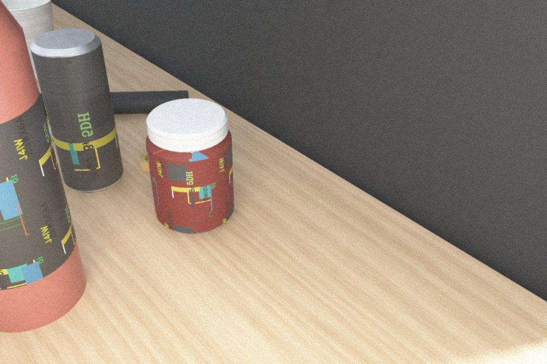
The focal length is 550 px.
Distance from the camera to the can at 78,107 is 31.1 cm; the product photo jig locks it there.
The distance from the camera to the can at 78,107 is 31.1 cm.
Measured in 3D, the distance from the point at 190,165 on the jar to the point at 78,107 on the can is 8 cm.
